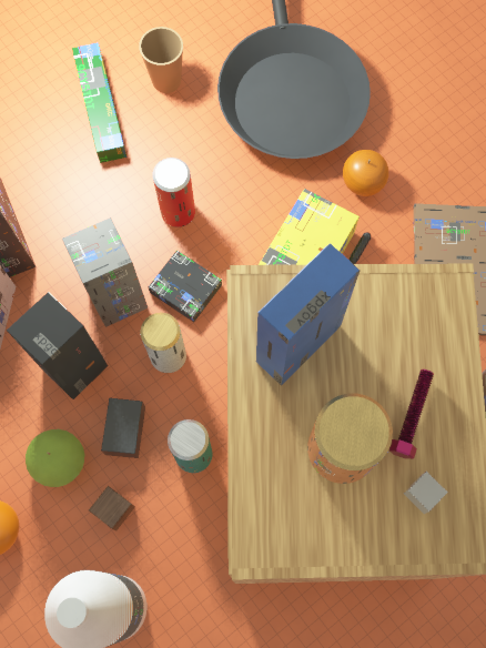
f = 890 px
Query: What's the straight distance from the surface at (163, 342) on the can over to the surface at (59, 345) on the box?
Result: 14.3 centimeters
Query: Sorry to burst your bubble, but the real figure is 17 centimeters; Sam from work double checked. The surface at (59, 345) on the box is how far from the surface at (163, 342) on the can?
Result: 17 centimeters
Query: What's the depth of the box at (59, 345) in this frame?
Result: 133 centimeters
